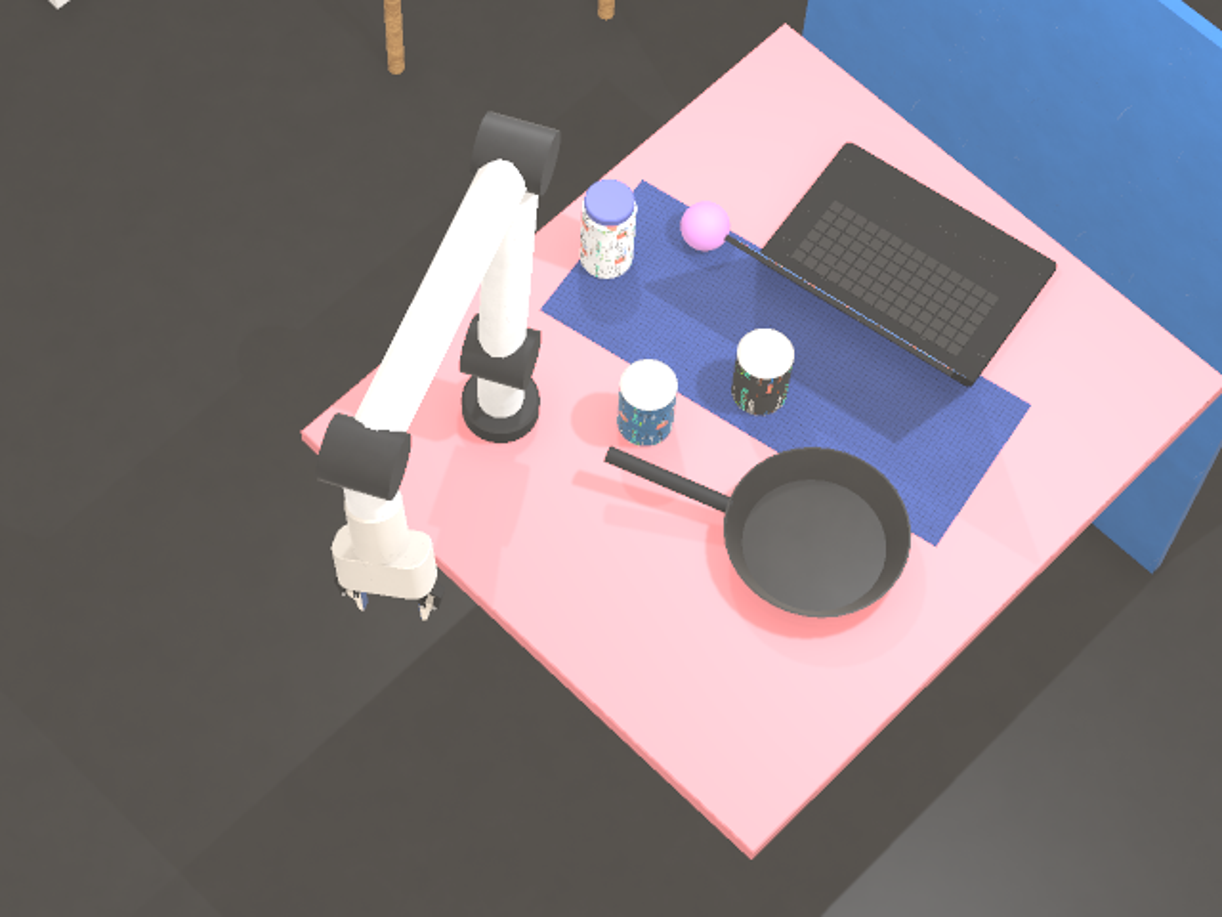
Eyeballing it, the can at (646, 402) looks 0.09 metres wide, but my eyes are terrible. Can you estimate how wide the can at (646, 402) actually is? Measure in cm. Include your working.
Depth ≈ 345.1 cm
Edge pixels: (620, 400), (675, 405)
Apparent size = √((675 - 620)² + (405 - 400)²) = 55 px
Focal length ≈ 2710 px
Physical size = depth · apparent size / focal length = 345.1 · 55 / 2710 = 7.0 cm
